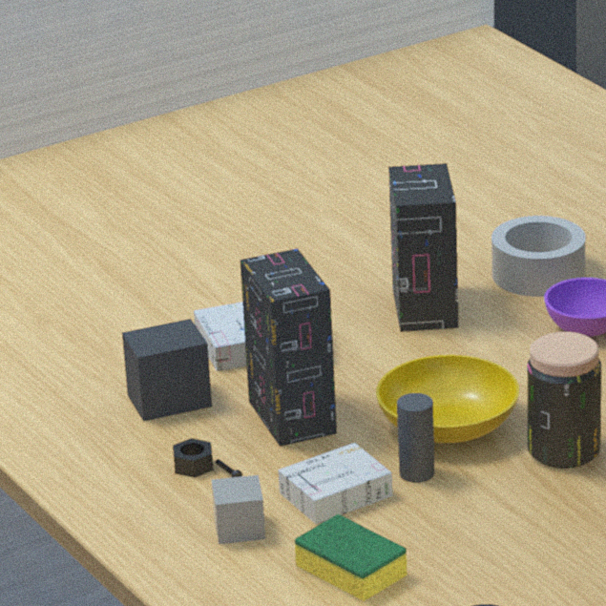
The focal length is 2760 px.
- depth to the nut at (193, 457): 2.75 m.
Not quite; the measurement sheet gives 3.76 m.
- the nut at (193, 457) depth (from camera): 3.76 m.
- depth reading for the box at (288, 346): 3.77 m.
